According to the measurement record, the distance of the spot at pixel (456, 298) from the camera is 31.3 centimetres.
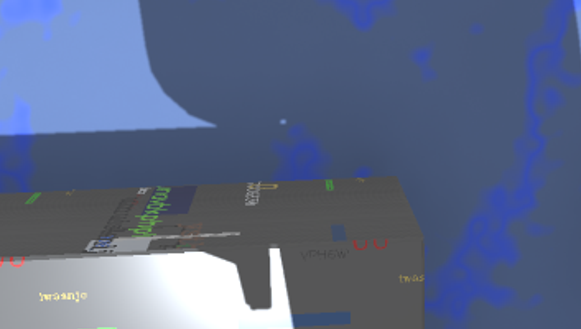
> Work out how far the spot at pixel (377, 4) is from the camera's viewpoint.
28.2 centimetres
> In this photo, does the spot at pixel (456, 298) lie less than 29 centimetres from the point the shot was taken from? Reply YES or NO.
NO
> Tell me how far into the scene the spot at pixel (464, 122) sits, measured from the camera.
29.4 centimetres
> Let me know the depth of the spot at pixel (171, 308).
24.4 centimetres
